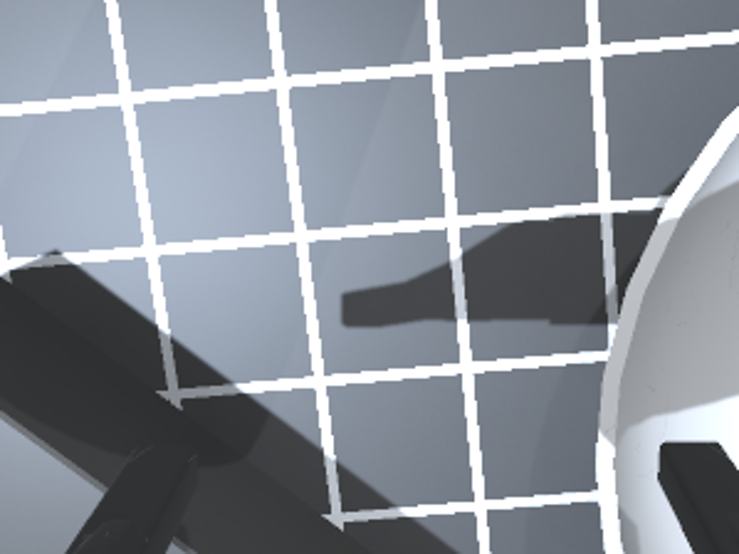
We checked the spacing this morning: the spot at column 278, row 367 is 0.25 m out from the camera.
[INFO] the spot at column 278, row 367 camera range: 0.25 m.
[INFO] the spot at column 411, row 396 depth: 0.25 m.
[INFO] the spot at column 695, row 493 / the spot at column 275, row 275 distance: 0.13 m.
